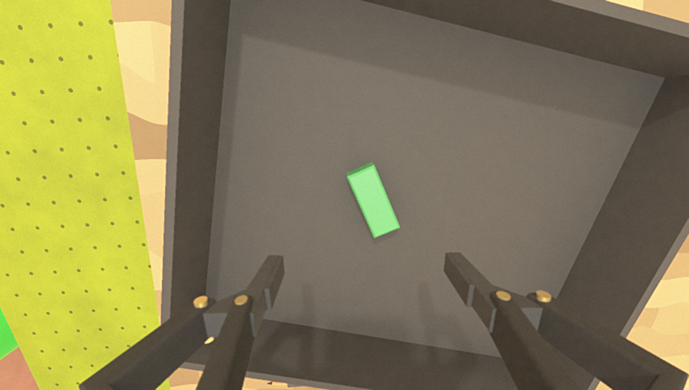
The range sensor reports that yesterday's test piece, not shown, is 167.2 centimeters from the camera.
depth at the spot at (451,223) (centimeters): 20.8
